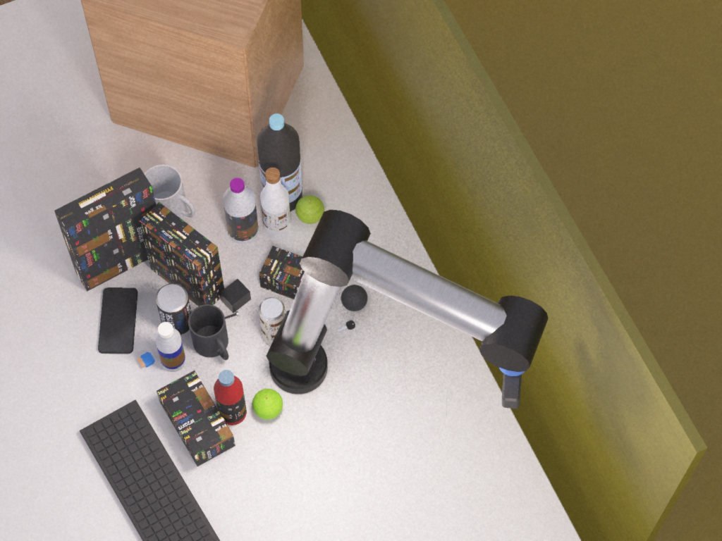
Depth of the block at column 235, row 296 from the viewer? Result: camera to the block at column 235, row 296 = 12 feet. 12 feet
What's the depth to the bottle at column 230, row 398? Roughly 11.2 feet
